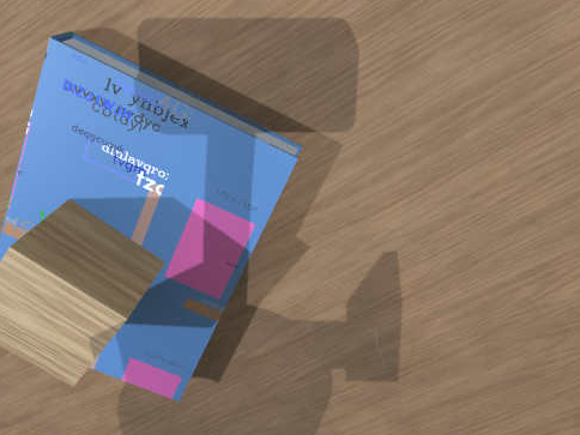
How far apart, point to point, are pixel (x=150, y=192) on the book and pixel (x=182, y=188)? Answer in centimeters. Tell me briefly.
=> Somewhere around 1.6 cm.
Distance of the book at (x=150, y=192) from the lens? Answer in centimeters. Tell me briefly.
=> Roughly 28.1 cm.
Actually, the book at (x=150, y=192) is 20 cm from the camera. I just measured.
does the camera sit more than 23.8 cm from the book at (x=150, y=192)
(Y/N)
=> N
